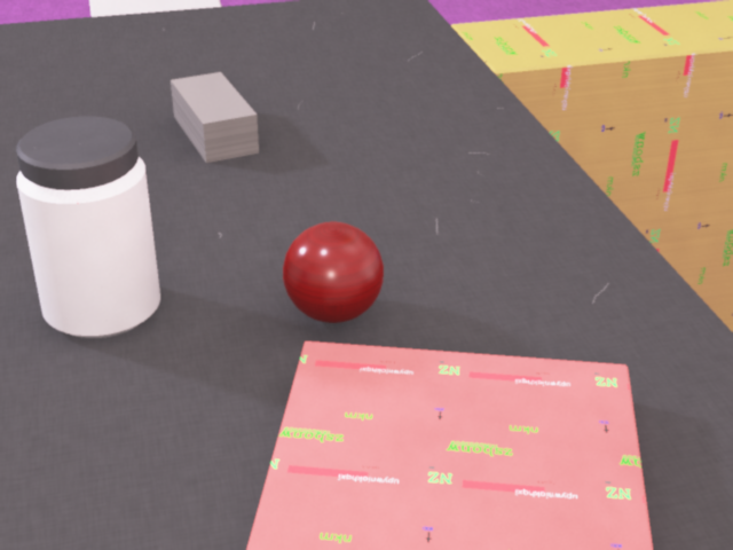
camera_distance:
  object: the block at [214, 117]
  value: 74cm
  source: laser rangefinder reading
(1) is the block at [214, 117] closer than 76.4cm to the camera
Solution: Yes
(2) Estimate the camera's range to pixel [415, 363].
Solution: ~52.2cm
